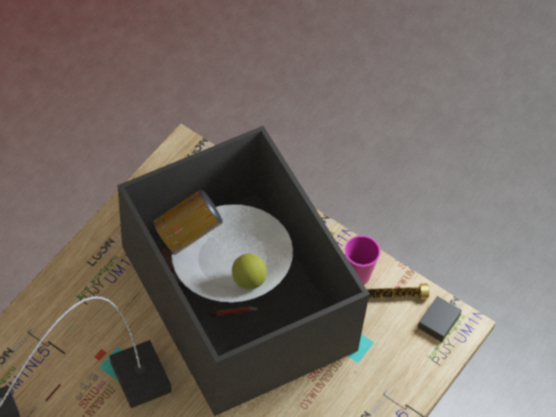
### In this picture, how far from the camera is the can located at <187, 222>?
2.76 m

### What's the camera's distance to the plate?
2.85 m

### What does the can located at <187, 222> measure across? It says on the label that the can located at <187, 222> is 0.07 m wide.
0.07 m

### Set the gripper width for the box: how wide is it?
0.06 m

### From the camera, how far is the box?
2.81 m

